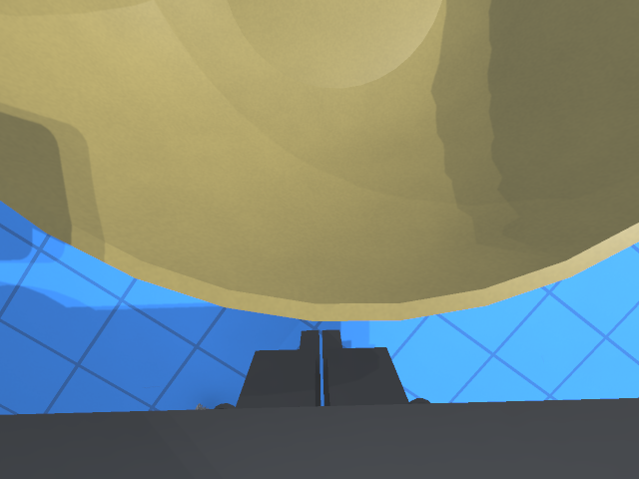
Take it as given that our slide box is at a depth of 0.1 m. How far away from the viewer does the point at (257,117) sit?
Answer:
Somewhere near 0.097 m.
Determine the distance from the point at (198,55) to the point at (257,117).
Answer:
Estimated: 0.023 m.
